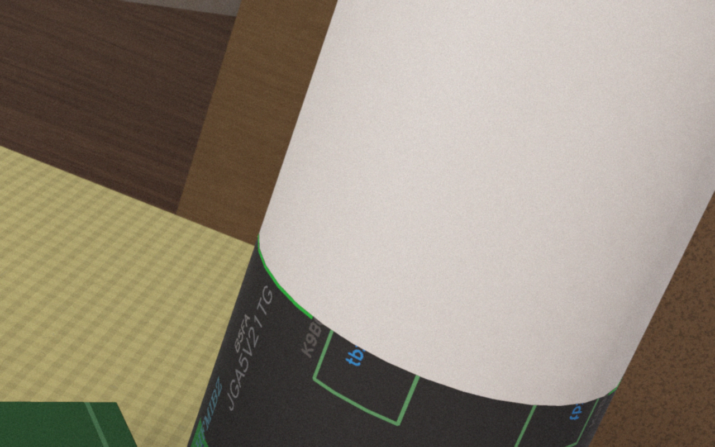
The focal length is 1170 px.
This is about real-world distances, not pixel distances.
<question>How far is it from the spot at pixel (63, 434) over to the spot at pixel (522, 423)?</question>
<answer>approximately 12.1 centimeters</answer>
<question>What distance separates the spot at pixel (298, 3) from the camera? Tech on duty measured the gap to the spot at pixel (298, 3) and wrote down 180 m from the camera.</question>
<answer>It looks closer to 176.4 centimeters, so I'd double-check that 180 m.</answer>
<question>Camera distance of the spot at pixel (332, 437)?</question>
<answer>approximately 23.6 centimeters</answer>
